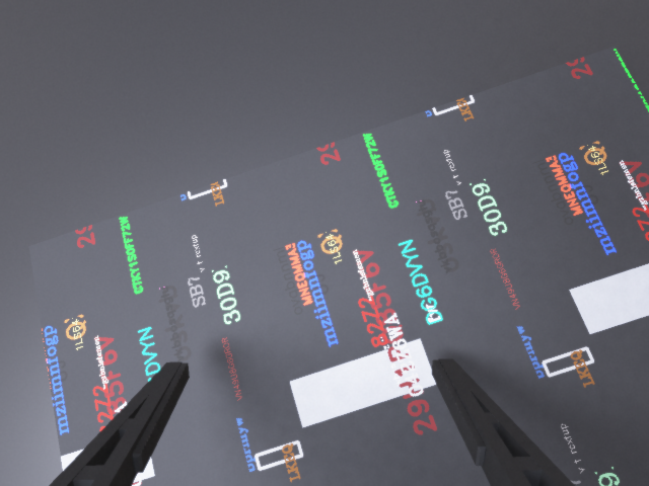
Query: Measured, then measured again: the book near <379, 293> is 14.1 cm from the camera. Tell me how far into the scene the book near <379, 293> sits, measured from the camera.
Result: 14.1 cm
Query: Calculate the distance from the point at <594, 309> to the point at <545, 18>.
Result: 13.1 cm
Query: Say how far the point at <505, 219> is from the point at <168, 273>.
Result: 12.4 cm
